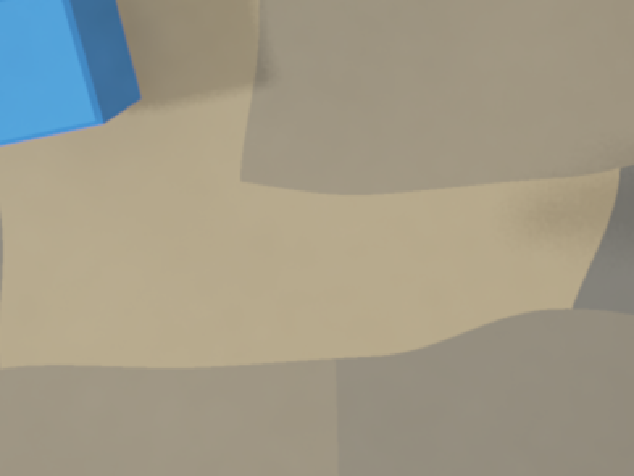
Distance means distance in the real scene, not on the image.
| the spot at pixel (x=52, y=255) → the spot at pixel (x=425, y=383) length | 116 millimetres. |
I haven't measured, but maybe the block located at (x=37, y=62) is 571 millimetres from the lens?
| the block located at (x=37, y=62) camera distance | 175 millimetres. |
